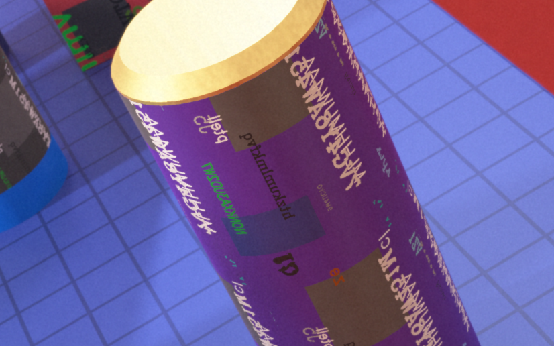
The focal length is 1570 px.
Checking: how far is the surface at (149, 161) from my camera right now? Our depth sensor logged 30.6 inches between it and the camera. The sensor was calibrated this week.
30.6 inches.
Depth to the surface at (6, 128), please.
29.9 inches.
